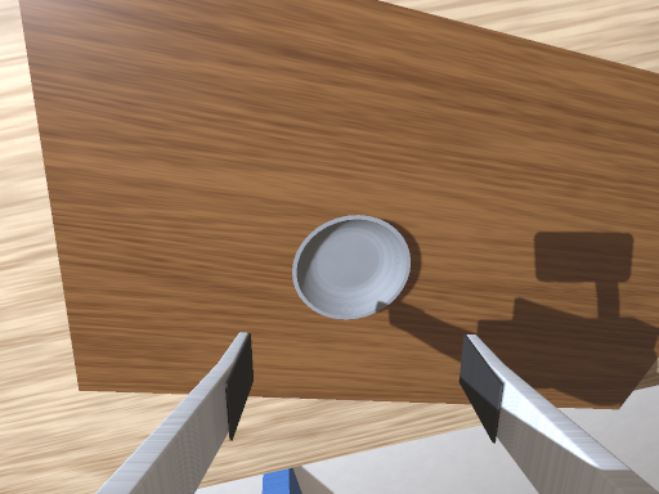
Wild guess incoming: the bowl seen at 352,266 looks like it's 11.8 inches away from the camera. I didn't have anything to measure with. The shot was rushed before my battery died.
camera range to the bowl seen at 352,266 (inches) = 10.4
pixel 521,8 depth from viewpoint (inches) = 8.1
